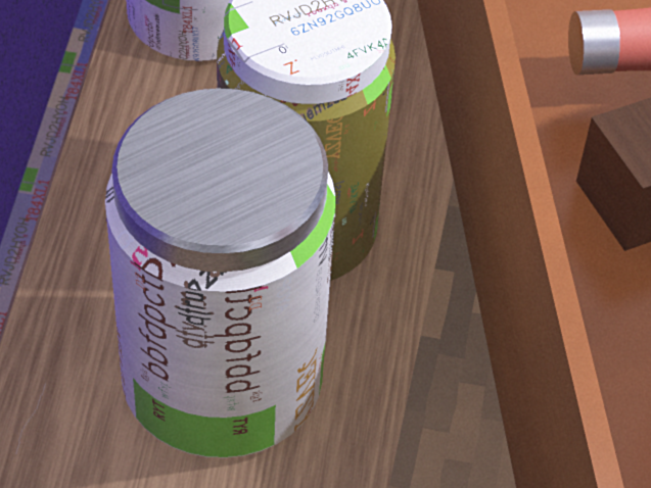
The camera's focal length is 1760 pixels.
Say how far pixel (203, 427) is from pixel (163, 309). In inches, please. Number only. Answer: 3
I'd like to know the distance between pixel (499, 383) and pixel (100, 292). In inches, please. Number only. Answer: 7.1
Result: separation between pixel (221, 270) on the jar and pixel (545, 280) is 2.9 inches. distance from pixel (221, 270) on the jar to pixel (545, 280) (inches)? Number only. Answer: 2.9
